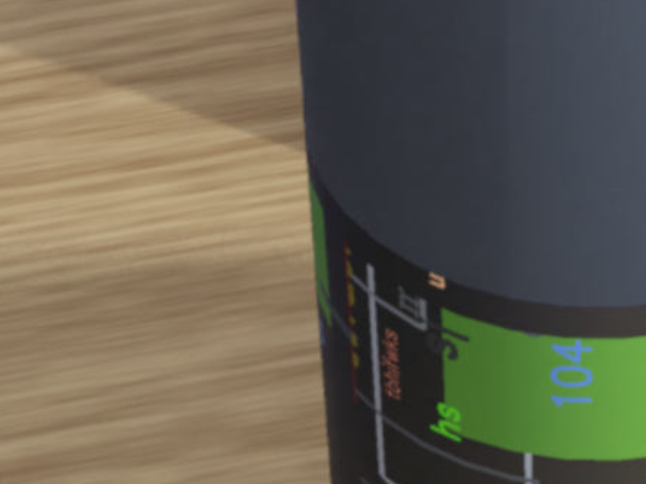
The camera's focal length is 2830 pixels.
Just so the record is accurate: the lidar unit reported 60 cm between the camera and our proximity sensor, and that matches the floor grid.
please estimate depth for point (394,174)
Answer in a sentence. The camera sees point (394,174) at a depth of 39.4 cm.
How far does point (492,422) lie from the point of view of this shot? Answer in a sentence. Measured from the camera, point (492,422) is 41.6 cm away.
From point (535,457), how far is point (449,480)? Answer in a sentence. In the real scene, point (535,457) and point (449,480) are separated by 1.8 cm, point to point.
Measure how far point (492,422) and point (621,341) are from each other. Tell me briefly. Straight-line distance, point (492,422) to point (621,341): 2.7 cm.
